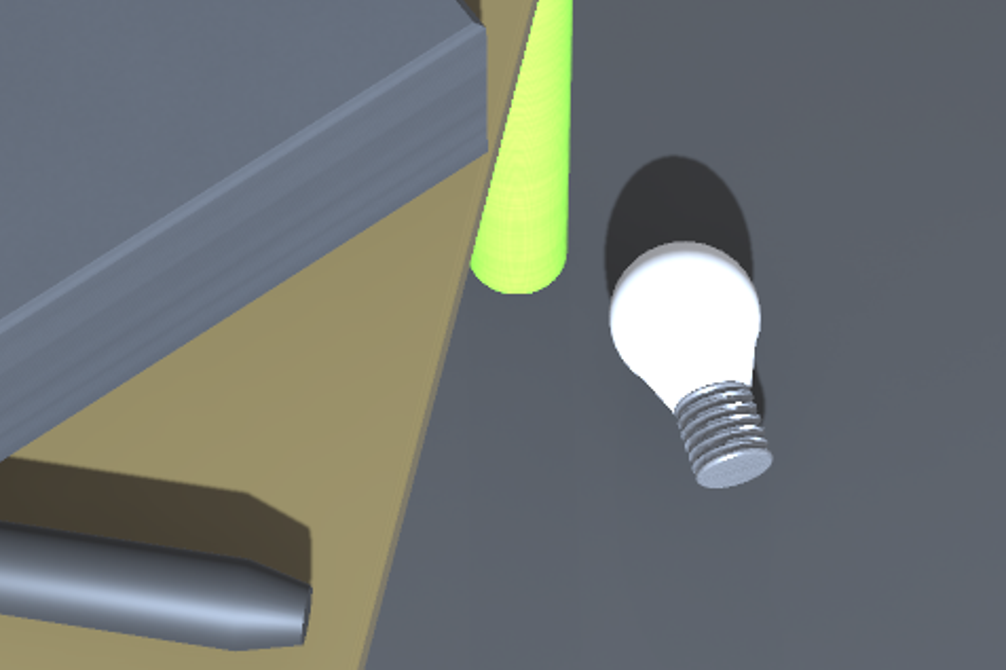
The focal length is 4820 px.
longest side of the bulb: 3.6 cm
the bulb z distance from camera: 70.2 cm
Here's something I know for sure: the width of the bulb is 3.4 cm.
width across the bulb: 3.4 cm
